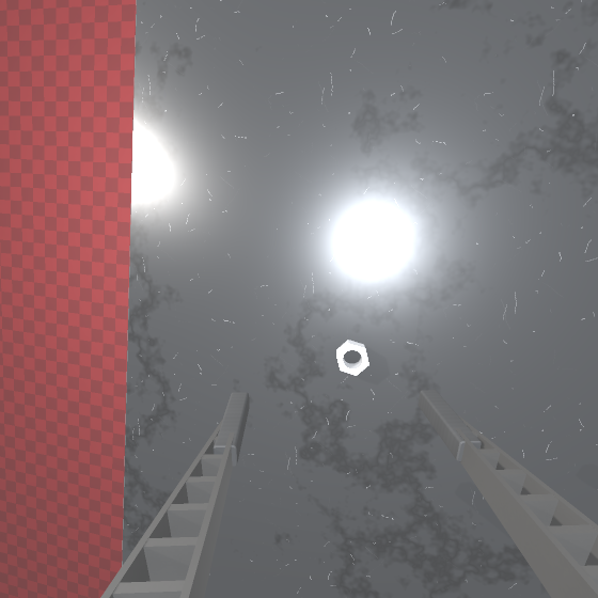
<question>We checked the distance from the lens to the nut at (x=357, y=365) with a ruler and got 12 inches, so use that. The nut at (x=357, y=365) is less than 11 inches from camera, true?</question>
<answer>No</answer>
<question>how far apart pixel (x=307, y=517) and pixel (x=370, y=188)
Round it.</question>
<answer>Straight line: 16 inches.</answer>
